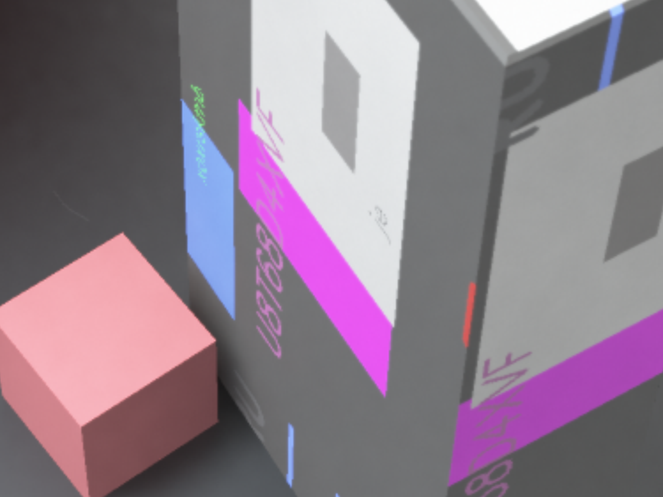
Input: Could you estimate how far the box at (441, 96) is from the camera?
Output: ~30.5 cm.
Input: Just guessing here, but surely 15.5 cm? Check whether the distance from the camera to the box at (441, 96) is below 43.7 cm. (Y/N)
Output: Y.
